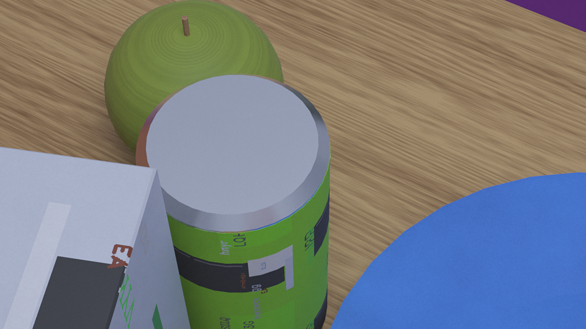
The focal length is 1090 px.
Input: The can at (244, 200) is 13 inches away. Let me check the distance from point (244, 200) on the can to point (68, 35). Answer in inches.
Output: The vector from point (244, 200) on the can to point (68, 35) has a length of 8.8 inches.
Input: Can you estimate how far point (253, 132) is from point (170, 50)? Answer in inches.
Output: The direct distance between point (170, 50) and point (253, 132) works out to 3.7 inches.
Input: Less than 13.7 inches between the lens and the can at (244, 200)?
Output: yep
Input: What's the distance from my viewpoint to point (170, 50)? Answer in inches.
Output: The distance from the camera to point (170, 50) is 16.7 inches.
